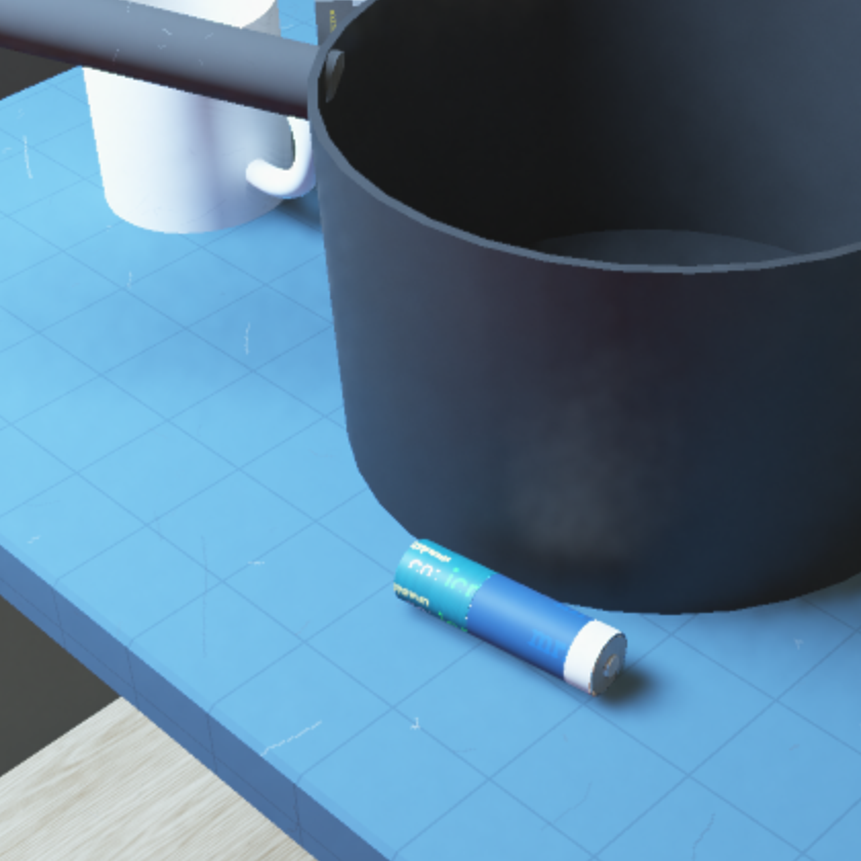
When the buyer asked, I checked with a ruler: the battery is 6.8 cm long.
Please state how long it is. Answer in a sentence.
Along its longest axis, the battery measures 6.8 cm.

